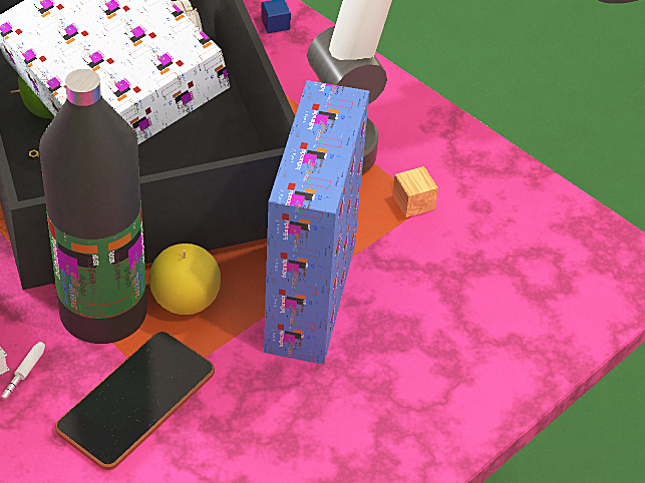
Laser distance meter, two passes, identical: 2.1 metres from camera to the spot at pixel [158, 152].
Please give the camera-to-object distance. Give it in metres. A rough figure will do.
2.1 metres
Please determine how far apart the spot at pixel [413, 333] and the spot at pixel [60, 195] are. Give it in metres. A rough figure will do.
0.5 metres
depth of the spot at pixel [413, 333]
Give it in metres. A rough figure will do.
1.9 metres
